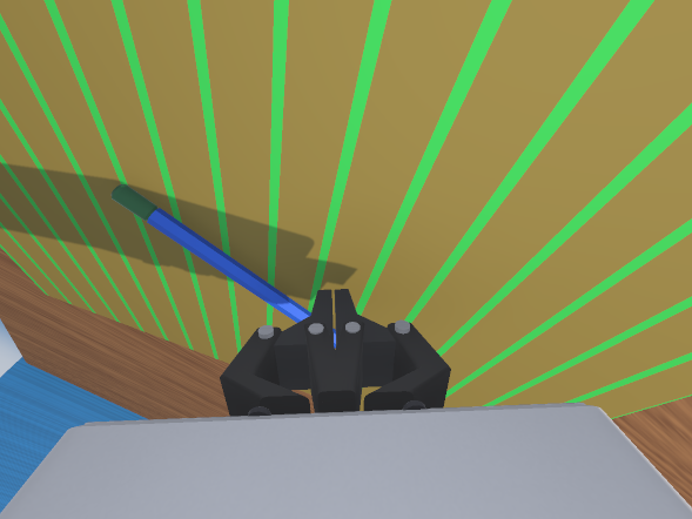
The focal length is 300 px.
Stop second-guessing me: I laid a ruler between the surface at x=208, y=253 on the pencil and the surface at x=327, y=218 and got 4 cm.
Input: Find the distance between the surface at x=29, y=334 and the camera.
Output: That's 25.5 cm.
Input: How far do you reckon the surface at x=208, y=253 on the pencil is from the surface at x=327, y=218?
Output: I get 4 cm.
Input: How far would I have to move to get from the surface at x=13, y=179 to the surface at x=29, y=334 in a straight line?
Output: 25 cm
